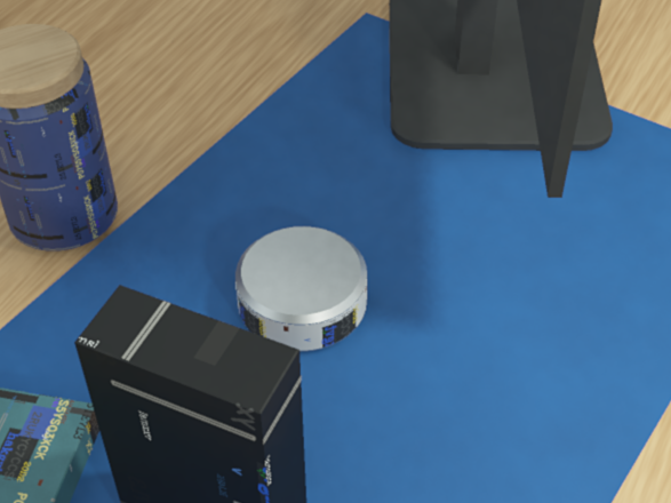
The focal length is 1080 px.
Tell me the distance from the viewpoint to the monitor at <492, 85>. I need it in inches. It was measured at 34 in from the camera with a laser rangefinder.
34 in
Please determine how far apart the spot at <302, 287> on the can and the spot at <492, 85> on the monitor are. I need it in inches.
11 in
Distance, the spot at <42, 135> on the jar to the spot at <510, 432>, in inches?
13.5 in
